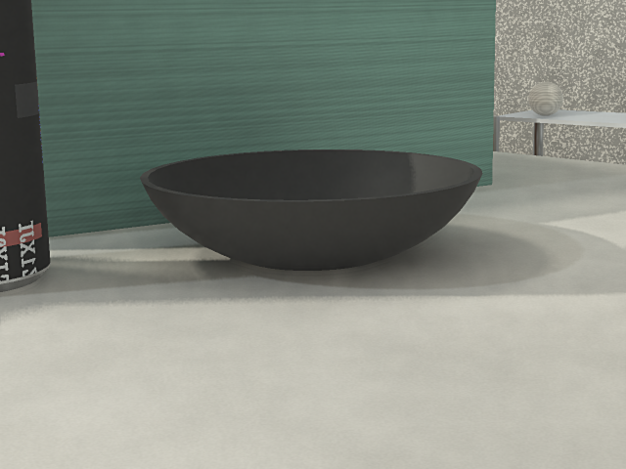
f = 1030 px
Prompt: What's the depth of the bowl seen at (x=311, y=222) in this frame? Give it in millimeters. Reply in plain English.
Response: The bowl seen at (x=311, y=222) sits about 345 mm away.

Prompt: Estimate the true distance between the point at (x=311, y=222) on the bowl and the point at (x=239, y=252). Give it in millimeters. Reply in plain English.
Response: That's roughly 37 mm.

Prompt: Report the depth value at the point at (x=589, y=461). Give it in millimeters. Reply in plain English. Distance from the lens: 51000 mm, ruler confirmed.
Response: Roughly 218 mm. The 51000 mm figure must have the wrong number or unit.

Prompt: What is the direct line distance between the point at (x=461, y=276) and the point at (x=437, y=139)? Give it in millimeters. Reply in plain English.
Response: Around 183 mm.

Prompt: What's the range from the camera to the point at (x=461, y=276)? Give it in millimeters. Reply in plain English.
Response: That's 372 mm.

